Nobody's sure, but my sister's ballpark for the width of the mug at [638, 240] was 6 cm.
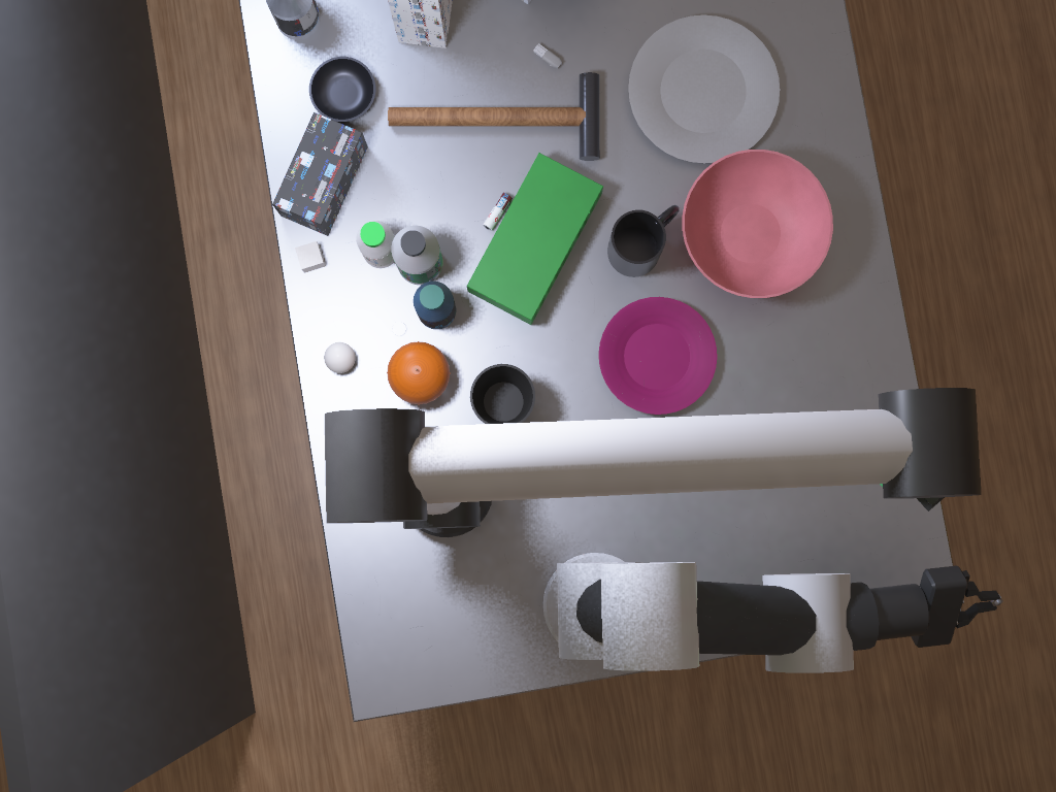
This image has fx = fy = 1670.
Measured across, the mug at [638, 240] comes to 7 cm.
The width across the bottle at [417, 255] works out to 6 cm.
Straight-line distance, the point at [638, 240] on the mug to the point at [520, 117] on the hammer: 22 cm.
